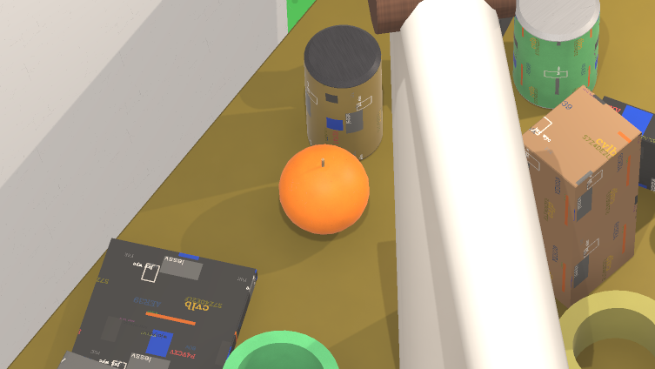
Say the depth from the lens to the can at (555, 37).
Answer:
About 382 centimeters
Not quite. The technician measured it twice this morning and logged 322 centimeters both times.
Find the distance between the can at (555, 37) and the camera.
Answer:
322 centimeters
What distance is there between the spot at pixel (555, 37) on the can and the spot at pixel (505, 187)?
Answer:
About 69 centimeters
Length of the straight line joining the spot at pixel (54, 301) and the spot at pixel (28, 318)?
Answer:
About 4 centimeters
